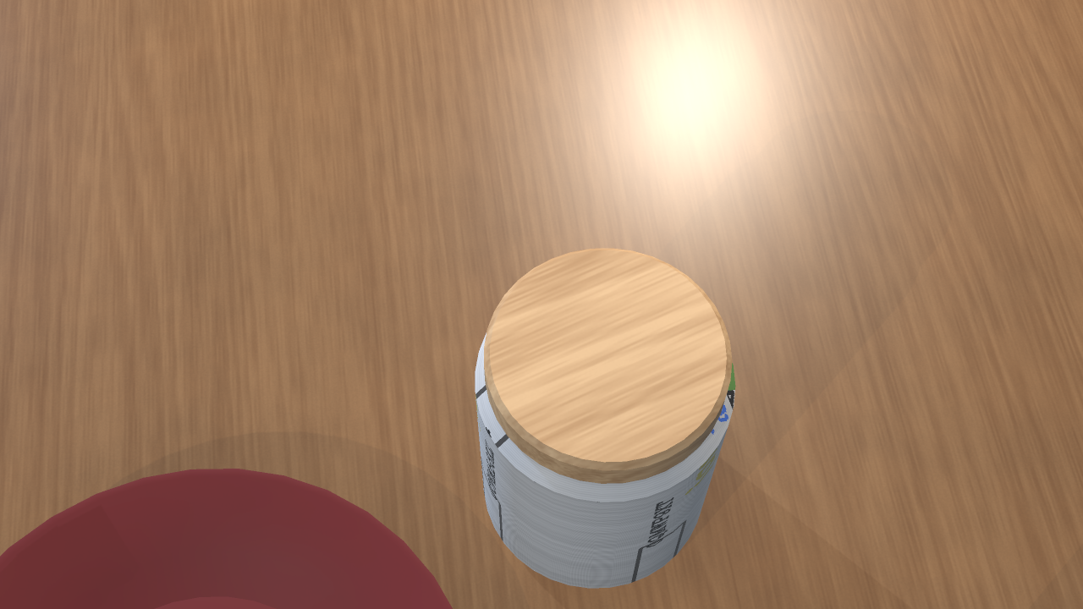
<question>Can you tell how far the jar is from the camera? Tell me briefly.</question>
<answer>Maybe 41.8 centimeters.</answer>
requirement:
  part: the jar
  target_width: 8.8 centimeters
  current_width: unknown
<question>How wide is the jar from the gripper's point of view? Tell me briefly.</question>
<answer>Something like 8.3 centimeters.</answer>
